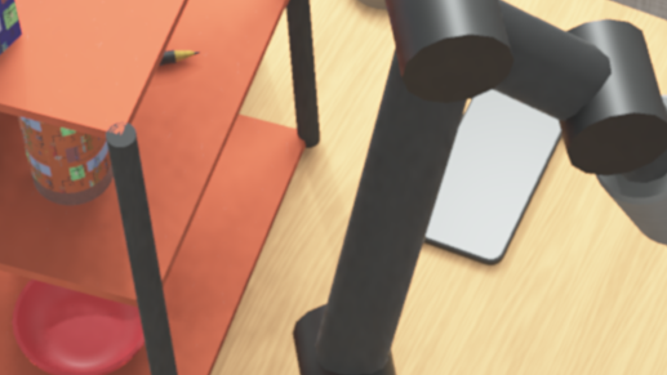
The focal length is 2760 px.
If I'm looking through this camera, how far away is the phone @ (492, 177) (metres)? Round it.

2.1 meters

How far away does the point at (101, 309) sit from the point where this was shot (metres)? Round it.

2 meters

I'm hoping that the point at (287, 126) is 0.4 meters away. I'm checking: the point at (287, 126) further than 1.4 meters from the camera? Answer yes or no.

yes

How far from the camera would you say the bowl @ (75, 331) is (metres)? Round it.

2 meters

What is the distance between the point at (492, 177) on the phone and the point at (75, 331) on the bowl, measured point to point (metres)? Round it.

0.3 meters

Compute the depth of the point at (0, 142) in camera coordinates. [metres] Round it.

1.9 meters

